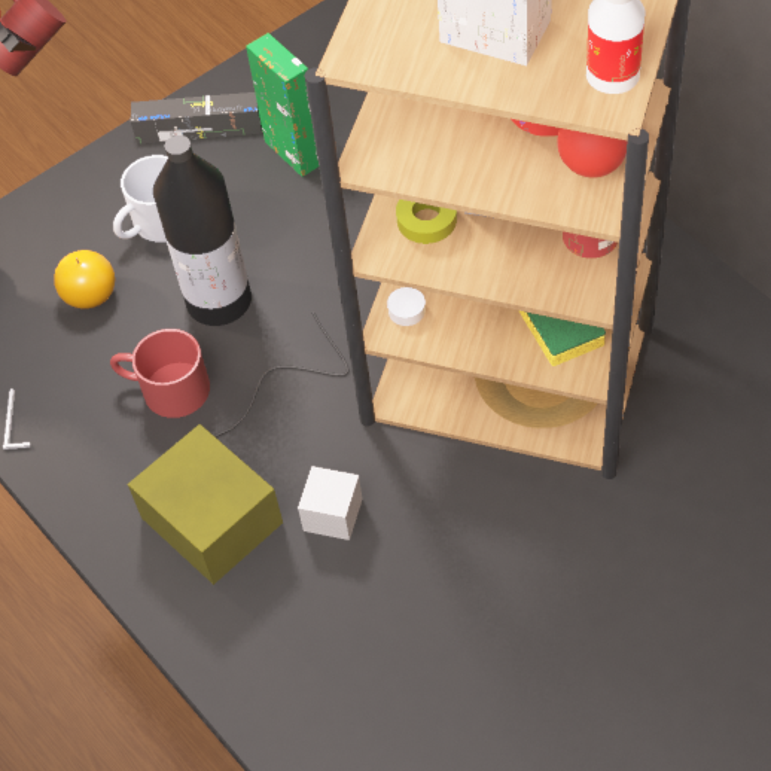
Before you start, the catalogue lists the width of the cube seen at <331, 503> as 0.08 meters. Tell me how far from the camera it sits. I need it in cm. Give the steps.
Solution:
Actual span = 8.0 cm, as given
Edges: (303, 497), (359, 508)
Apparent span = sqrt((359 - 303)^2 + (508 - 497)^2) = 57 px
Focal length: about 1590 px
Depth = focal length * actual span / apparent span = 1590 * 8.0 / 57 = 223.2 cm
